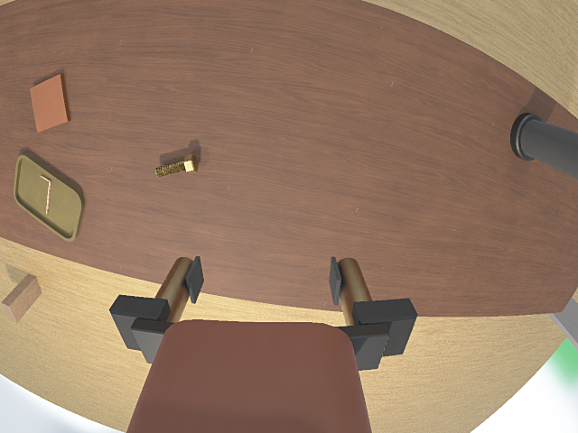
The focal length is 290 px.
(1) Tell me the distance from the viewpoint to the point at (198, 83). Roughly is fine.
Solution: Measured from the camera, the point at (198, 83) is 36 cm away.
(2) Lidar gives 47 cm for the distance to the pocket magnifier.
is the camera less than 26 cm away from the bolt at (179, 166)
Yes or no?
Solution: no
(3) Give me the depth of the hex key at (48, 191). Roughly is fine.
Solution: Relative to the camera, the hex key at (48, 191) sits at a depth of 41 cm.
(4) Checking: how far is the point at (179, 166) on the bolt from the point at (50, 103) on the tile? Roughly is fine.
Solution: As the crow flies, the point at (179, 166) on the bolt to the point at (50, 103) on the tile is 28 cm.
